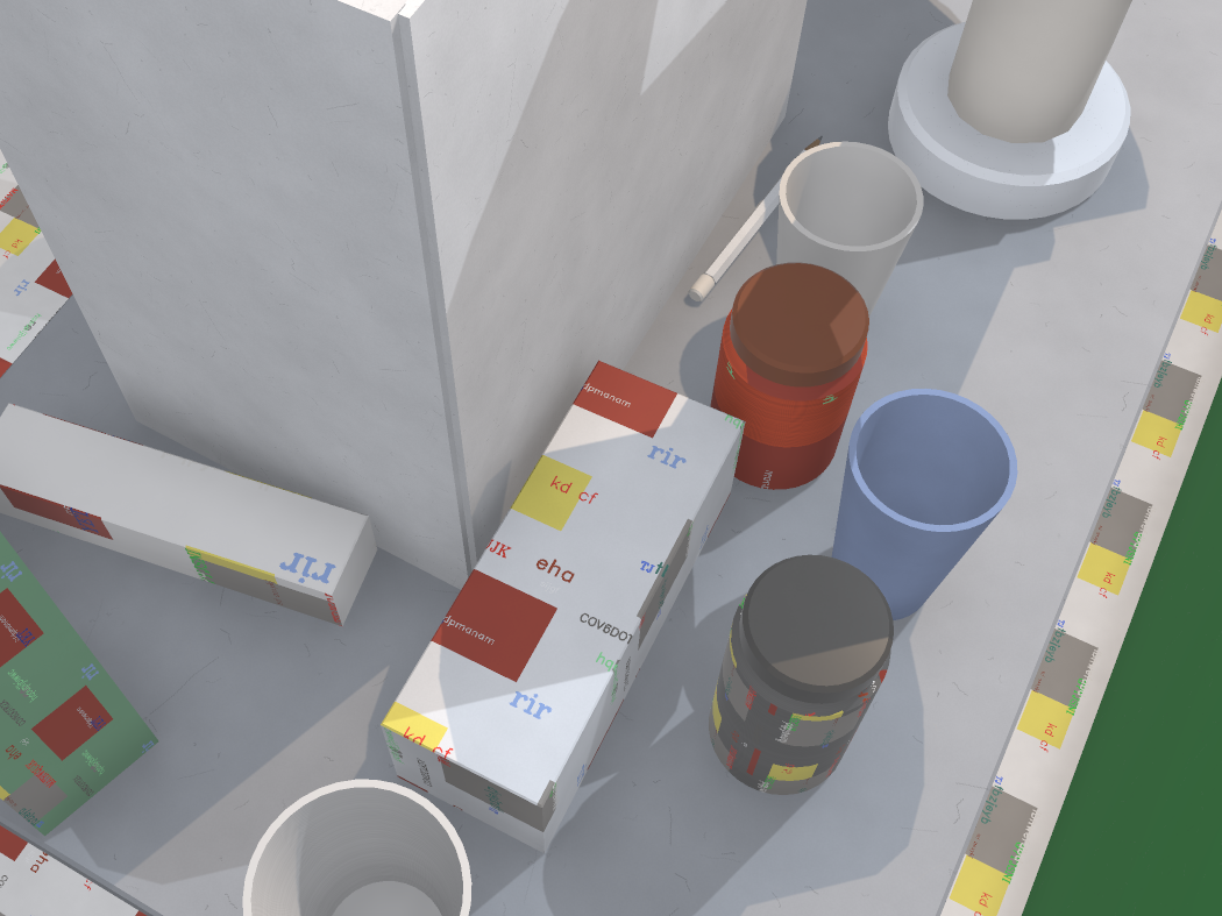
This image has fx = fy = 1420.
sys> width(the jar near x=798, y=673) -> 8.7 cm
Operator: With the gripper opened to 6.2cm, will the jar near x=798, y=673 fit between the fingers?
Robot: nope
